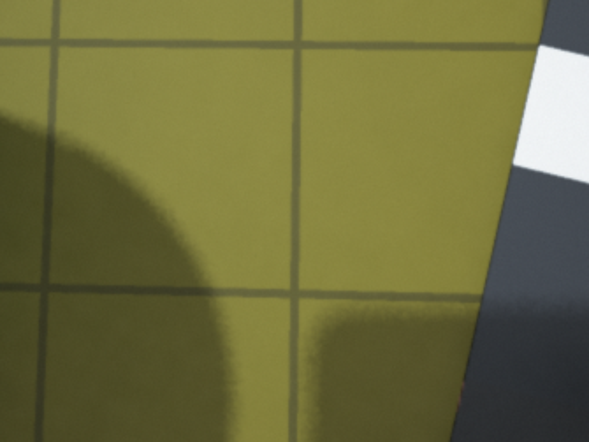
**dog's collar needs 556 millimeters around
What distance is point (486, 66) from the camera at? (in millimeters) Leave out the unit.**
105

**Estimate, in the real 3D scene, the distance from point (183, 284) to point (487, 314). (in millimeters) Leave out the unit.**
46

